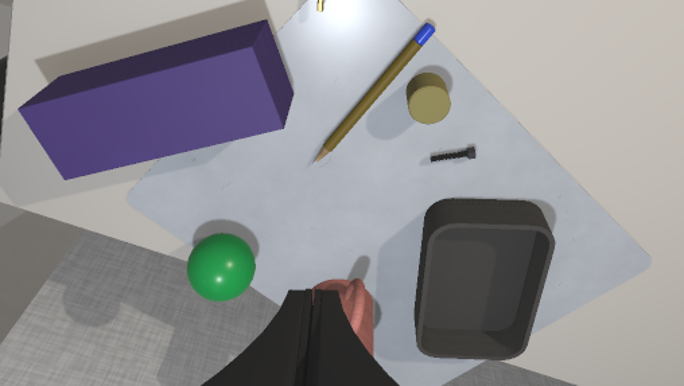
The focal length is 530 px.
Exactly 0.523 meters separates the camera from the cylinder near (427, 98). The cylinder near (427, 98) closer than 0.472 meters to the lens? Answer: No
